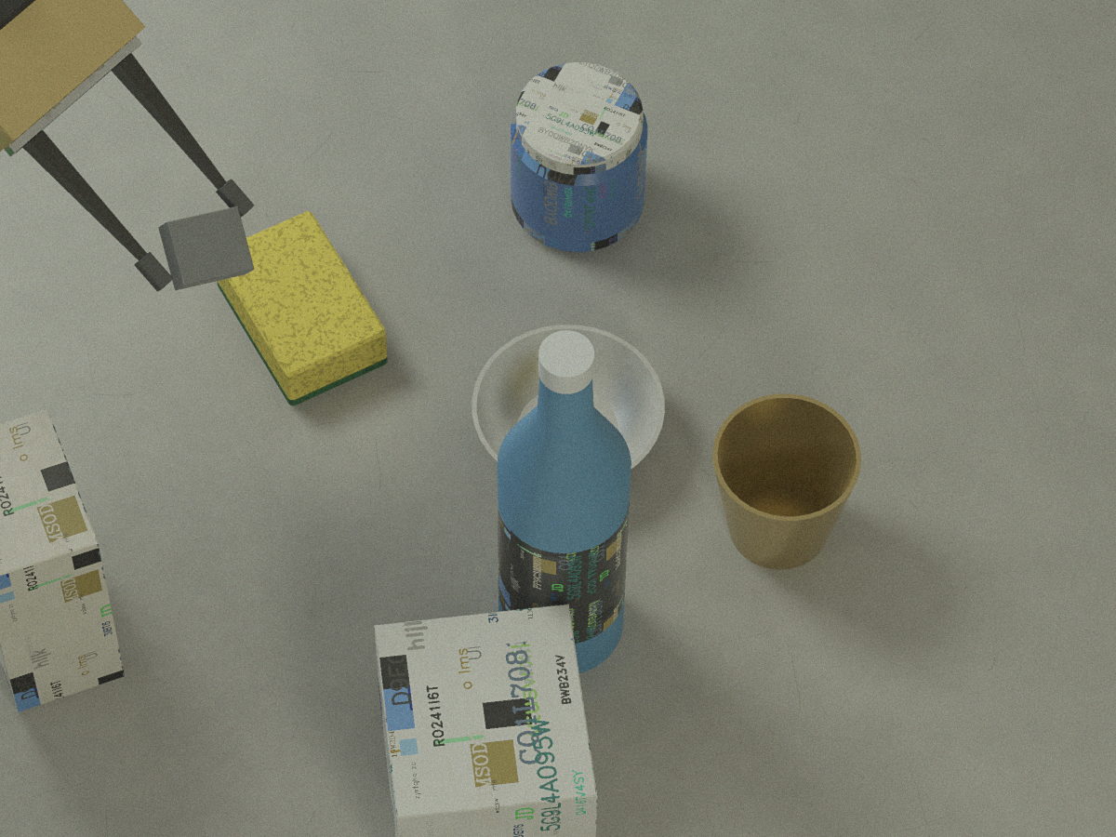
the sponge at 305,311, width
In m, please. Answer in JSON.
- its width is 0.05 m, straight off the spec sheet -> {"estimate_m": 0.05}
